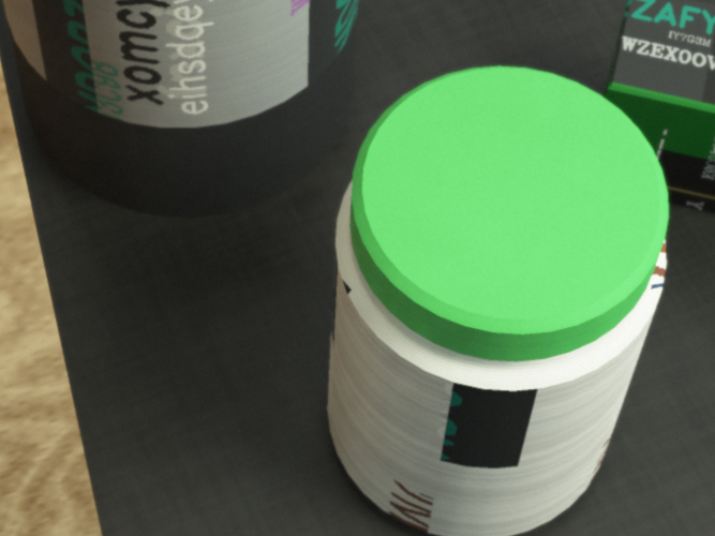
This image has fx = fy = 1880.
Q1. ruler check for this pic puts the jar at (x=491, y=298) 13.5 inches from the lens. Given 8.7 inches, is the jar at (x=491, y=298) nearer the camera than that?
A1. nope

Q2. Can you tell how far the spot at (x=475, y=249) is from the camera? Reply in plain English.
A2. Depth: 13.7 inches.

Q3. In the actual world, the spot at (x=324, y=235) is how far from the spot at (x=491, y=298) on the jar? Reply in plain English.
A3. Straight line: 5 inches.

